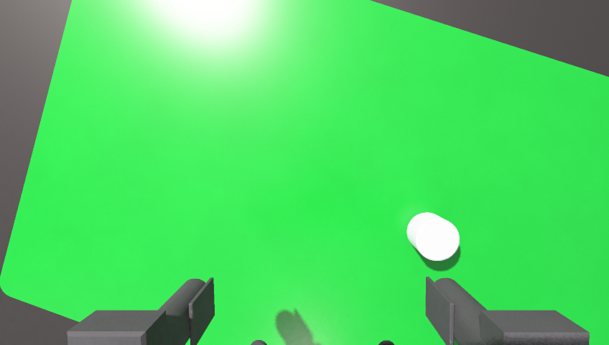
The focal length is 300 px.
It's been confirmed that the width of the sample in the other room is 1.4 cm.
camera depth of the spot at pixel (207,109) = 20.7 cm
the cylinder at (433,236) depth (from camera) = 18.3 cm
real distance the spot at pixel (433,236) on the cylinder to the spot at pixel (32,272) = 28.5 cm
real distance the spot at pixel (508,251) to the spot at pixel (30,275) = 34.2 cm
